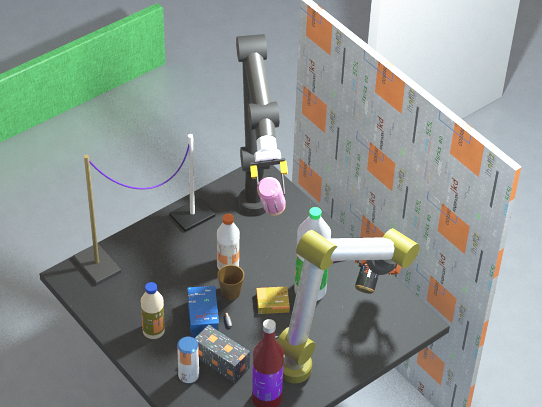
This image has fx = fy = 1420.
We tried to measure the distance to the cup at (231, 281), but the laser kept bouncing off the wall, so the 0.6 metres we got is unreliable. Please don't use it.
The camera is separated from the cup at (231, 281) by 3.9 metres.
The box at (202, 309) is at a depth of 3.8 metres.
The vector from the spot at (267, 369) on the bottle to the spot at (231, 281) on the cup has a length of 0.5 metres.
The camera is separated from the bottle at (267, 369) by 3.5 metres.
